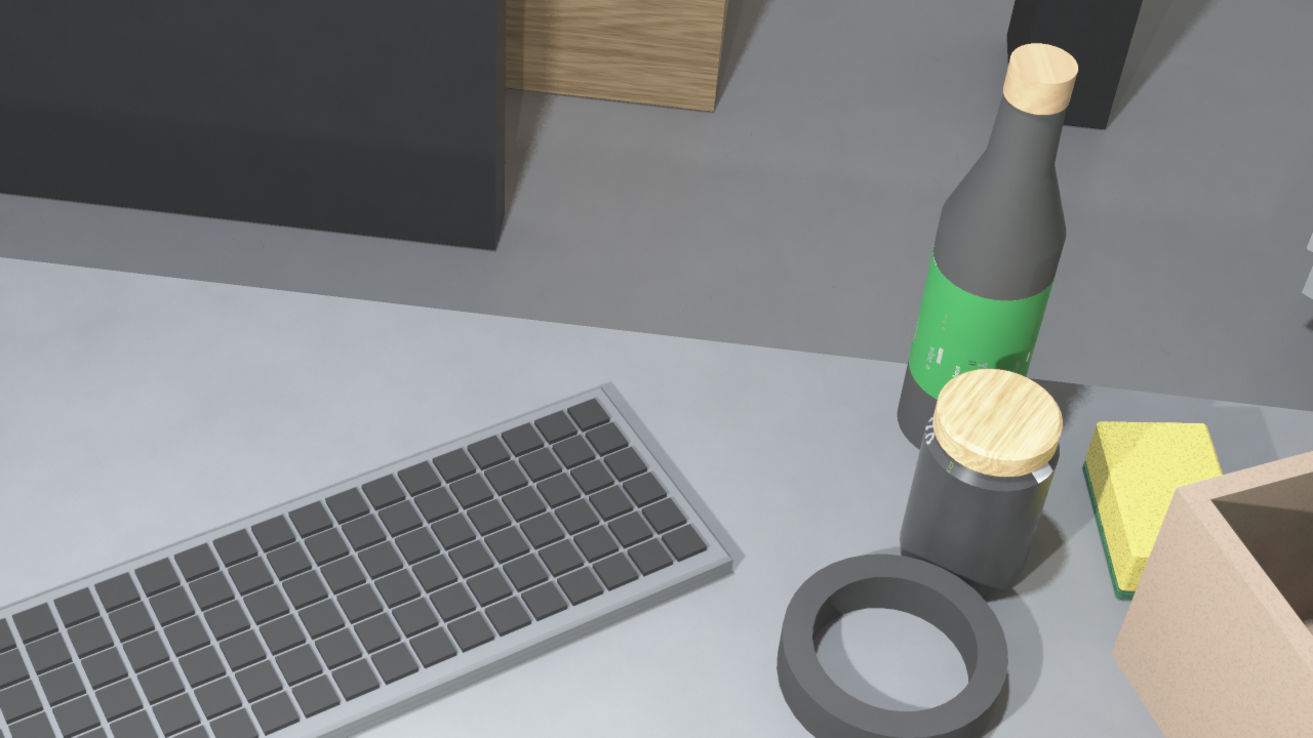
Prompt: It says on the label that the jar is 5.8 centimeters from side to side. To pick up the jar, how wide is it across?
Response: 5.8 centimeters.

